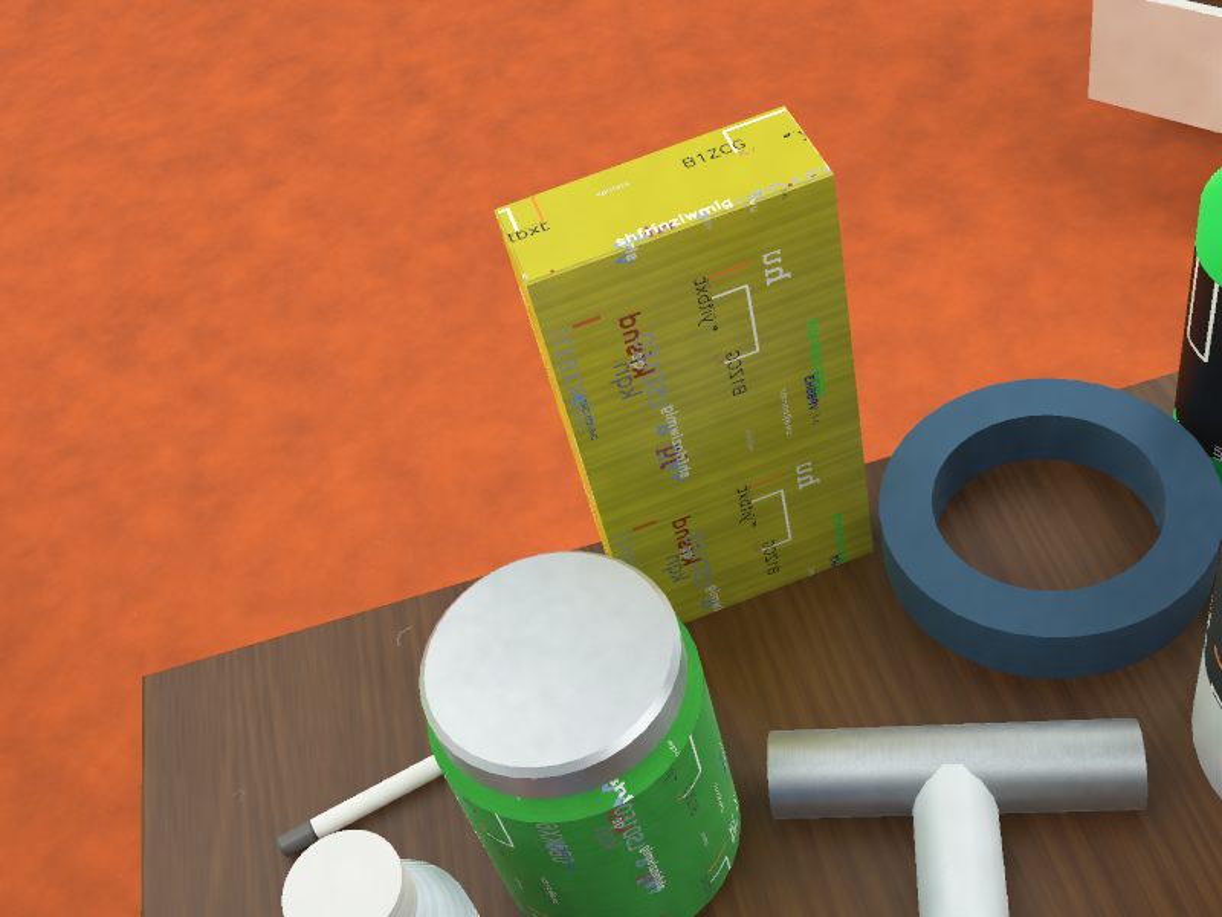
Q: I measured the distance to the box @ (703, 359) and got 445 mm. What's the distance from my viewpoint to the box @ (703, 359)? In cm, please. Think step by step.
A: Depth ≈ 44.5 cm (as stated)
No estimate is needed, so the answer is 44.5 cm.
